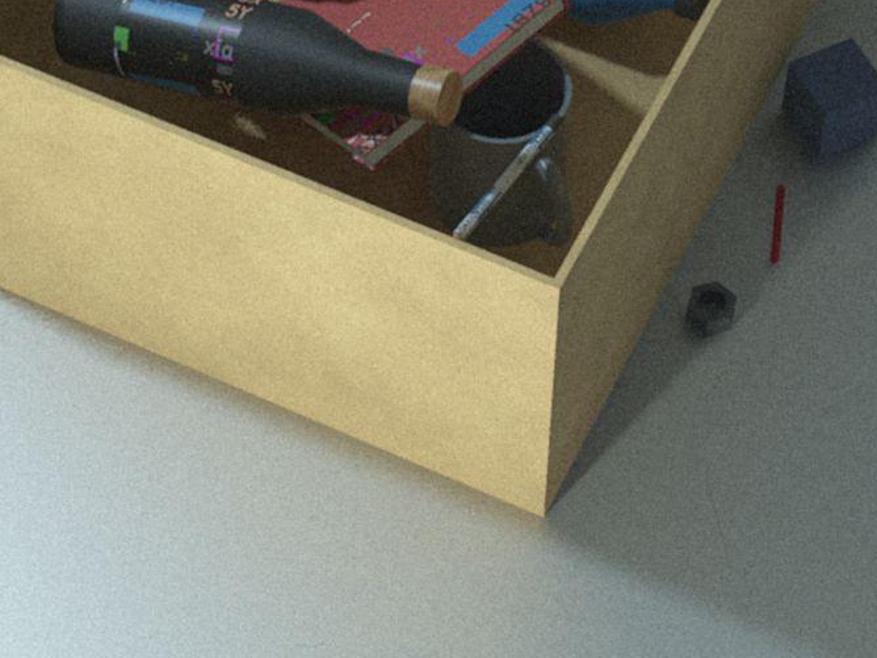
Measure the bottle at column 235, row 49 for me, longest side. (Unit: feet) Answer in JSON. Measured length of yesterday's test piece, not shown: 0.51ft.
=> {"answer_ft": 0.8}
